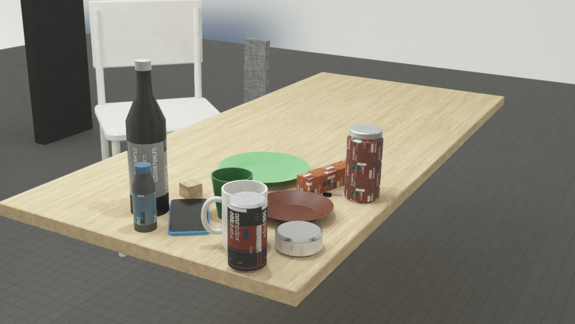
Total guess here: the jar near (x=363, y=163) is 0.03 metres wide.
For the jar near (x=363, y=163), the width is 0.07 metres.
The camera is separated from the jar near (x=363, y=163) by 1.4 metres.
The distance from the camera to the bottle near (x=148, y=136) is 1.29 metres.
